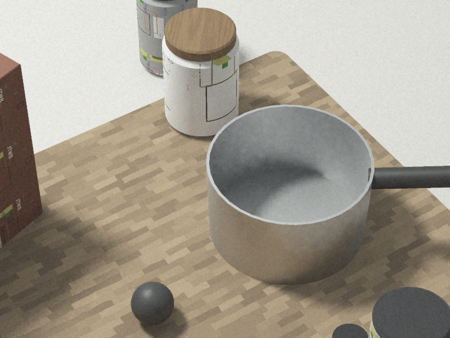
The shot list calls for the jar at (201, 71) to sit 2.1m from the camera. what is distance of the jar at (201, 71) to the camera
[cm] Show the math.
Real size ≈ 14.4 cm
Endpoints: (200, 7), (200, 136)
Size in the image = 136 − 7 = 129 px
Focal length ≈ 1290 px
Distance from the camera = focal length × real size / size in the image = 1290 × 14.4 / 129 = 144.0 cm
